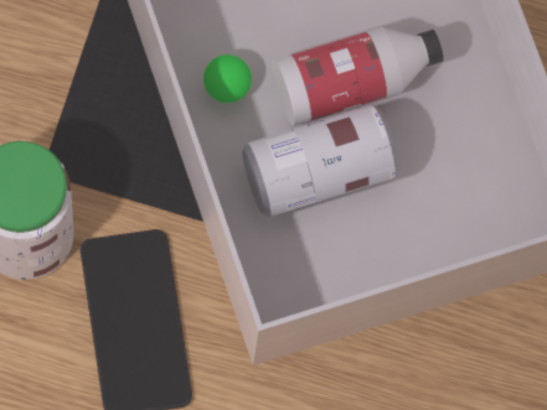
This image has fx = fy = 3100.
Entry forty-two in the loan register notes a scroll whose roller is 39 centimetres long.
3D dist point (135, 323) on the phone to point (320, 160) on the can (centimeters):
21
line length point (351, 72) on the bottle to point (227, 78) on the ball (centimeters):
11
